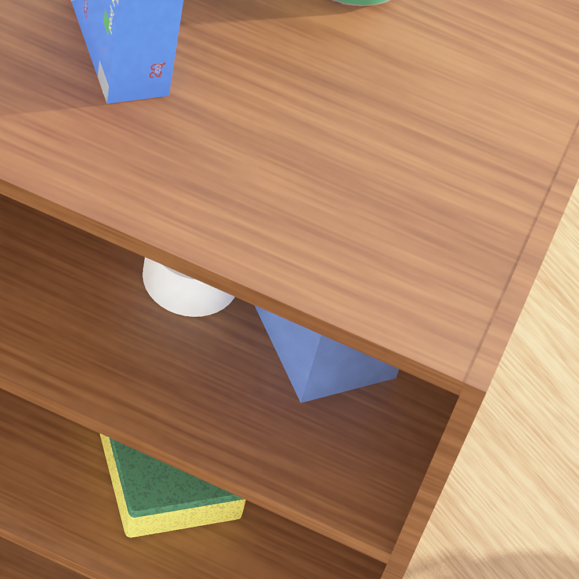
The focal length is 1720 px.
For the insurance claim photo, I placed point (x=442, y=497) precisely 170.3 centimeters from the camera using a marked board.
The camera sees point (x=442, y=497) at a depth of 170.3 centimeters.
